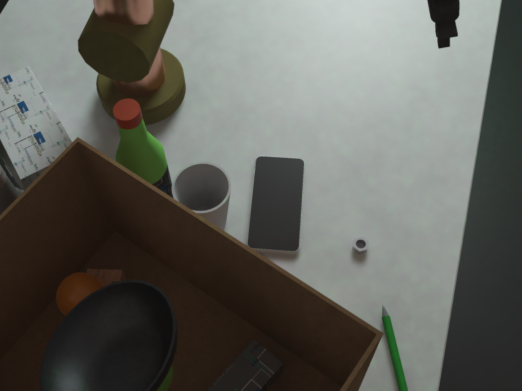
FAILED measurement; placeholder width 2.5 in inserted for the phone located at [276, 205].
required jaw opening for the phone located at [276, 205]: 2.8 in.
